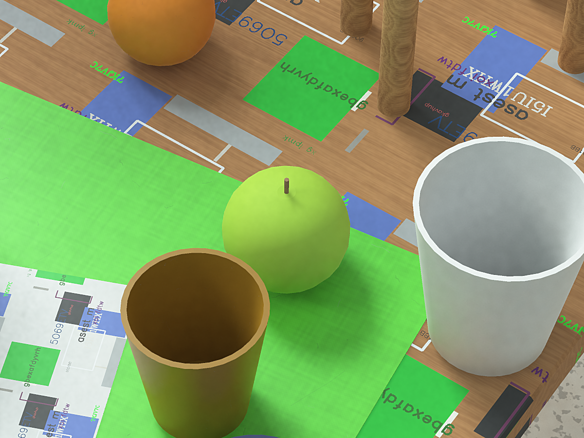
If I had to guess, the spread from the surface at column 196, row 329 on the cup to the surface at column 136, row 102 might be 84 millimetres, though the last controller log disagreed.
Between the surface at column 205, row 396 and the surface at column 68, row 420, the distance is 90 millimetres.
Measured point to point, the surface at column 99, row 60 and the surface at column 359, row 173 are 175 millimetres apart.
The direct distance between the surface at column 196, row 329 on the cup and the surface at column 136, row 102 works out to 187 millimetres.
